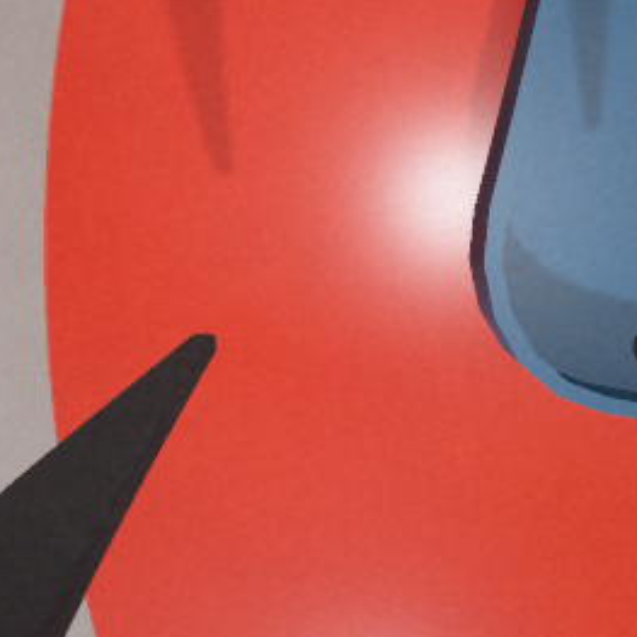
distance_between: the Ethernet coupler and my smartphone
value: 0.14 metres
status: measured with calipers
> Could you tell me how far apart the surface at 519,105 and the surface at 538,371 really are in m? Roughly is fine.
About 0.05 metres.
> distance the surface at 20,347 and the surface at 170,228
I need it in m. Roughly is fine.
About 0.52 metres.
